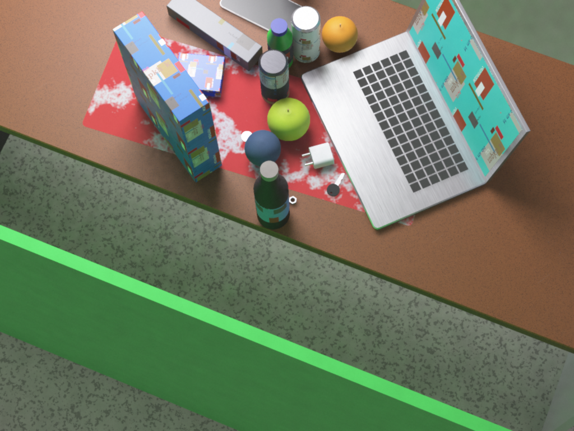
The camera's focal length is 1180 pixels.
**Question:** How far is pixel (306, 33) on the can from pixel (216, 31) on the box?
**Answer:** 0.2 m

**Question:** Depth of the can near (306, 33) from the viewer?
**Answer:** 2.13 m

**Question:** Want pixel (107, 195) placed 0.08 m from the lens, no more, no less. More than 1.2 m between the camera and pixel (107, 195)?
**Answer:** yes

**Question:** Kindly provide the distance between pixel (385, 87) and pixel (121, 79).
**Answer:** 0.5 m

